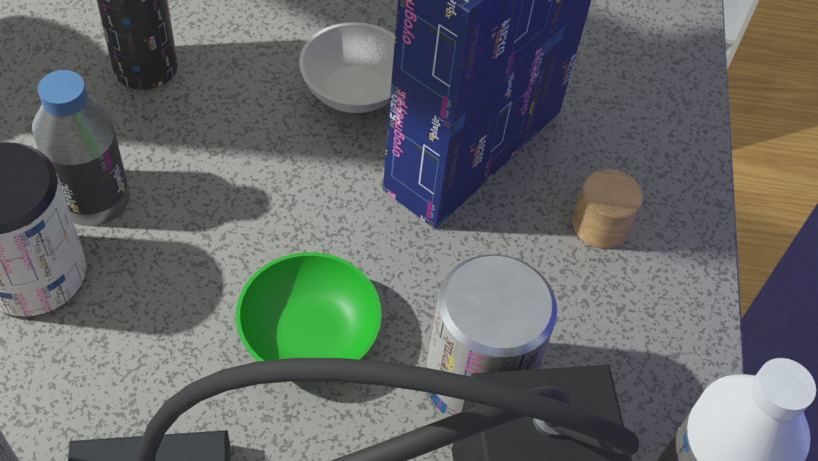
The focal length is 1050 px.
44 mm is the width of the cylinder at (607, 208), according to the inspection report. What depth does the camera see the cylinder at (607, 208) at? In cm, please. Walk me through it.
Real size = 4.4 cm (your figure)
Opposite edges: (579, 197), (634, 219)
Size in the image = sqrt((634 - 579)^2 + (219 - 197)^2) = 59 px
Depth = focal length * real size / size in the image = 1050 * 4.4 / 59 = 78.3 cm
